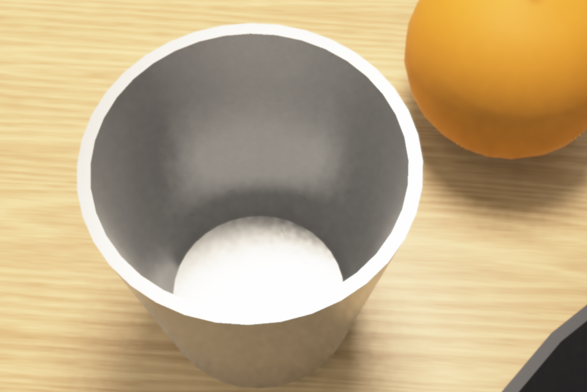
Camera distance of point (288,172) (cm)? 30 cm.
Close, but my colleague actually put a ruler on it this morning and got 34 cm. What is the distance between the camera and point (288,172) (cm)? 34 cm.
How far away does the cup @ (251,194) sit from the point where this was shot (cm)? 35 cm.
